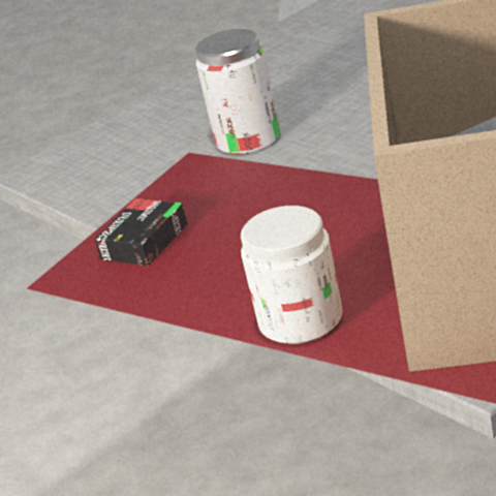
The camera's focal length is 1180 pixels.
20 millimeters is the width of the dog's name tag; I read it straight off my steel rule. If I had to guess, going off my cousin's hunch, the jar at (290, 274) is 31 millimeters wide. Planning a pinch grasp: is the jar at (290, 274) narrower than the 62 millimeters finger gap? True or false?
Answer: False
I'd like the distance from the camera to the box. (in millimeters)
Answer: About 1291 millimeters
